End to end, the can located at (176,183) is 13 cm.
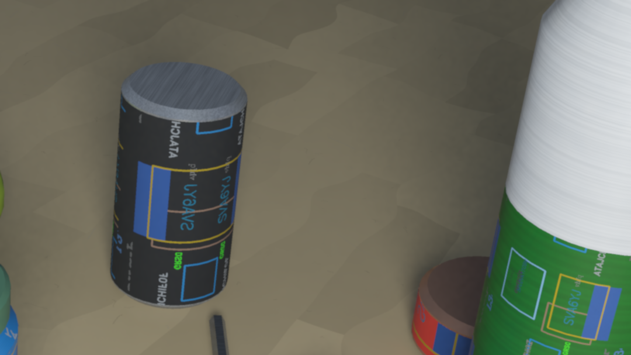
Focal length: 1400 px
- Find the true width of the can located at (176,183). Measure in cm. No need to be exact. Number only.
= 6
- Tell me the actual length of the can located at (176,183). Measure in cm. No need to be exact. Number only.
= 13
